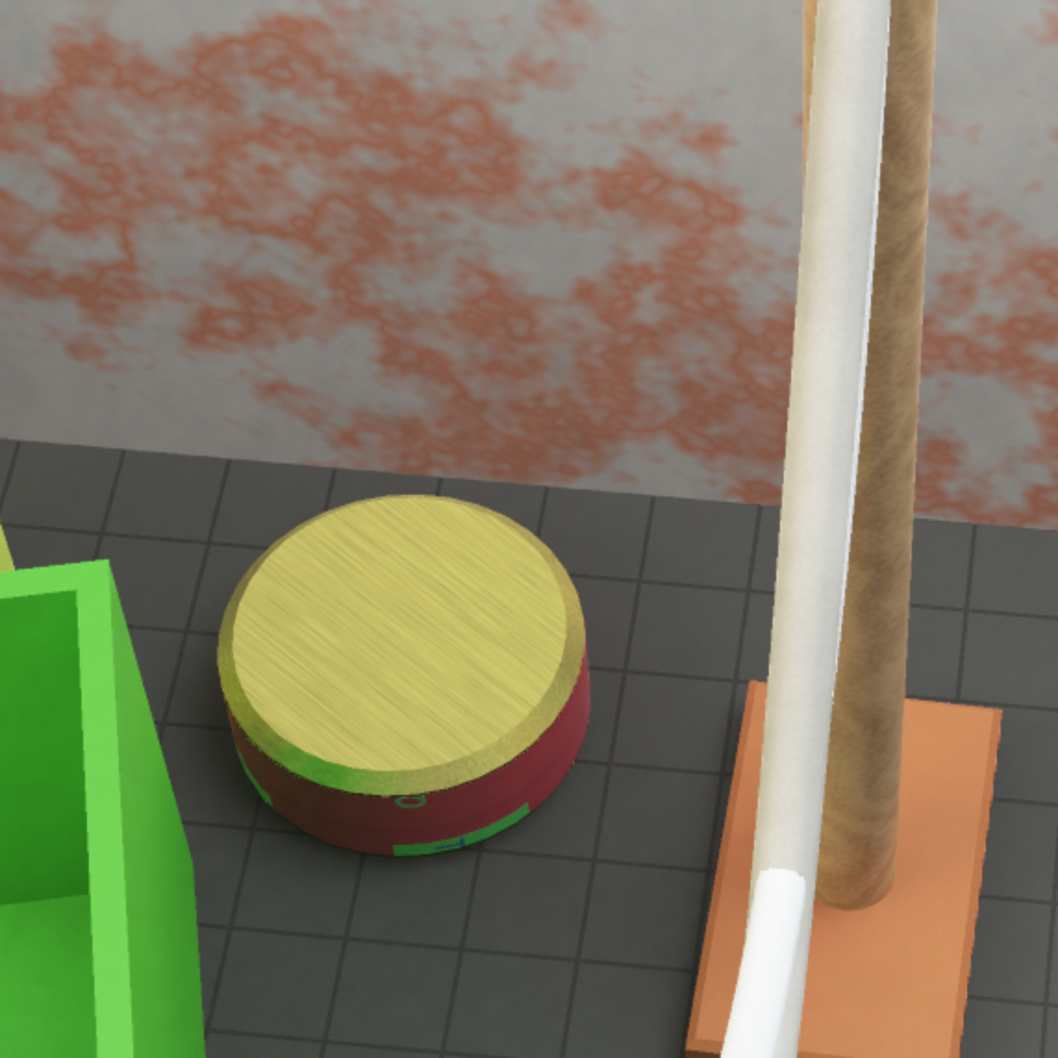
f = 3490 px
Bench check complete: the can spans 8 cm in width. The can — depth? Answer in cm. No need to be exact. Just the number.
77
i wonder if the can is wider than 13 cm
No.
